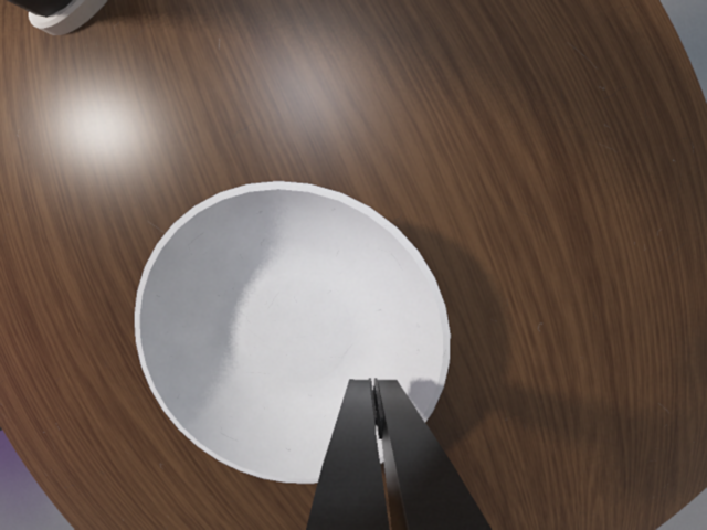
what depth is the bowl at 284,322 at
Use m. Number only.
0.18
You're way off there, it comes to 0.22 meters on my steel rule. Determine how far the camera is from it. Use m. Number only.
0.22
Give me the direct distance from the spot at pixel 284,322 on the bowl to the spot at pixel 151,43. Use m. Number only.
0.23
